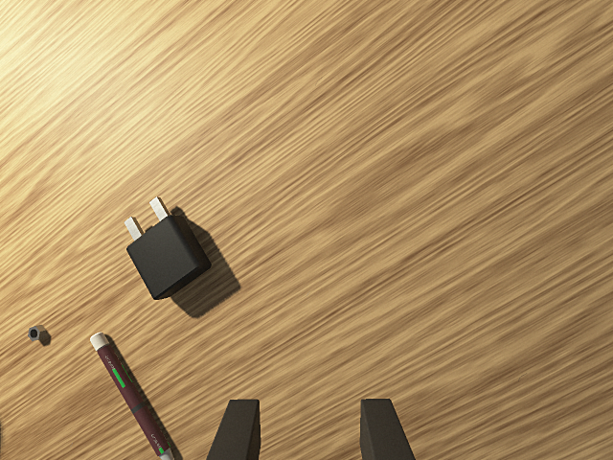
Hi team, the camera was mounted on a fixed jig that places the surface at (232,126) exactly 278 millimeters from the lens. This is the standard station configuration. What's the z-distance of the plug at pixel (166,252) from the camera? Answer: 264 millimeters
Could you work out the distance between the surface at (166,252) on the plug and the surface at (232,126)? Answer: 98 millimeters
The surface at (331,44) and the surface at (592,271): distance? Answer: 208 millimeters
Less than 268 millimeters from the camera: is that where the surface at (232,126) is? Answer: No
